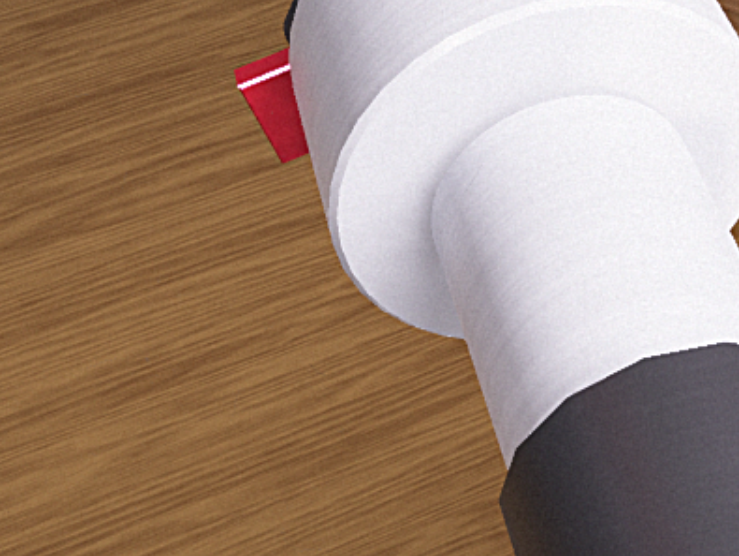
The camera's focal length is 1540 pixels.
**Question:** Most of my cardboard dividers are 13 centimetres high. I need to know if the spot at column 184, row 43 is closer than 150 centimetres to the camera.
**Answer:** No.

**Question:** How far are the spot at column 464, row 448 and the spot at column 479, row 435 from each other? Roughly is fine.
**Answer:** 2 centimetres.

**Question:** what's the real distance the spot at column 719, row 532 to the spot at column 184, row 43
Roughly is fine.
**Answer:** 194 centimetres.

